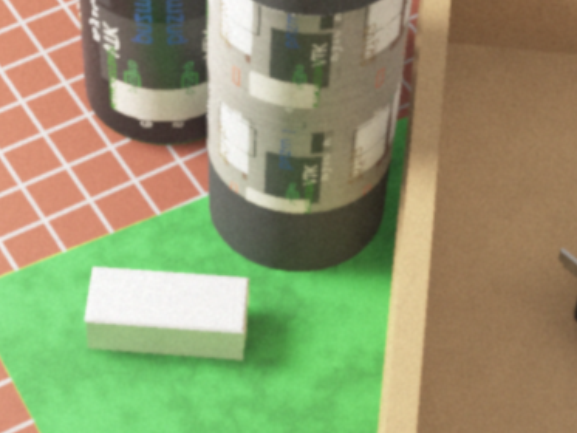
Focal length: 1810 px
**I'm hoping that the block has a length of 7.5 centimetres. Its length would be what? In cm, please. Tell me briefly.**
The span of the block along its longest direction is 6.3 centimetres.

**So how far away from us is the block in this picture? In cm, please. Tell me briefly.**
The depth of the block is 72.3 centimetres.

